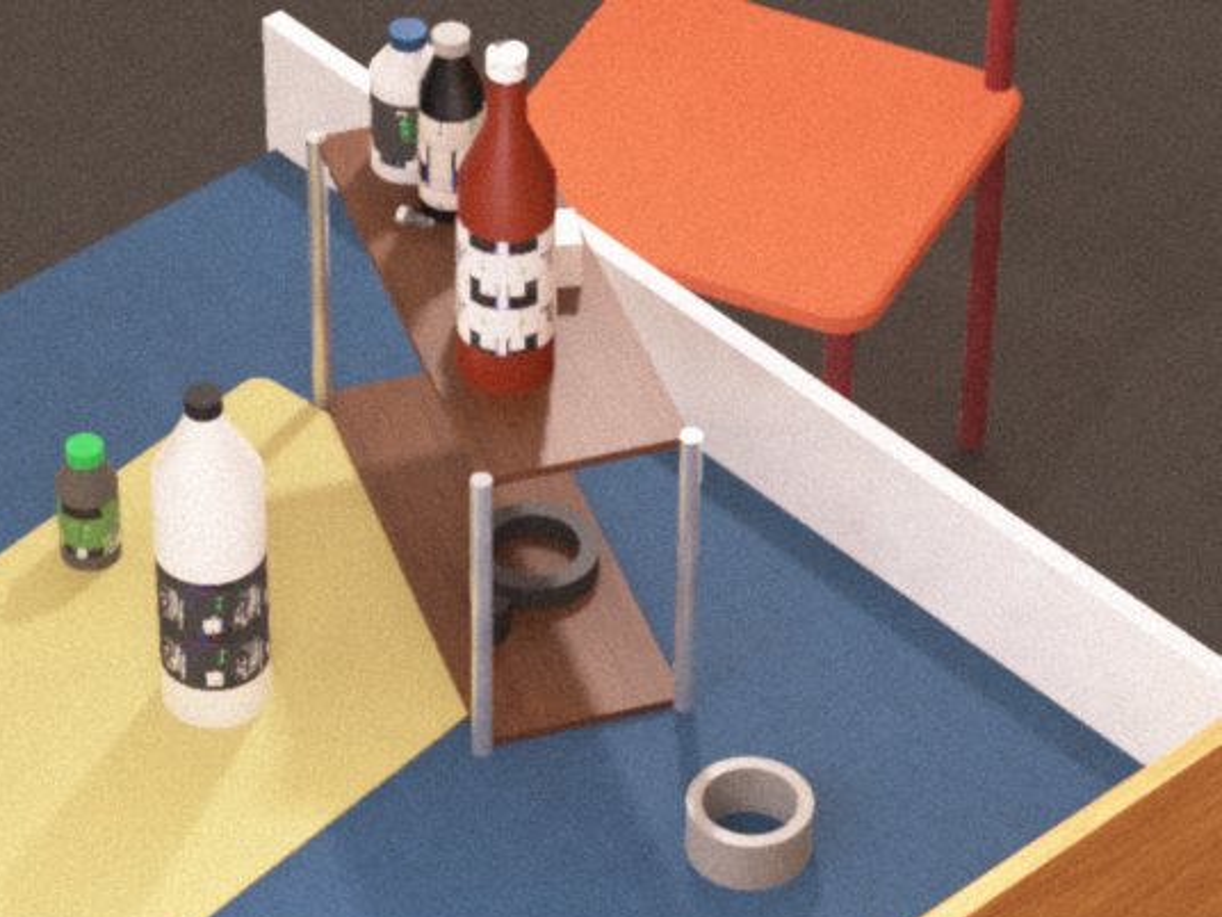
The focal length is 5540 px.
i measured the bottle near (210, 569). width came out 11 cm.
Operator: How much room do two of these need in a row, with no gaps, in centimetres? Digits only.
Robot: 22
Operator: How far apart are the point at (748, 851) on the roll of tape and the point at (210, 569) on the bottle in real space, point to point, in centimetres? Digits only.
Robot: 61
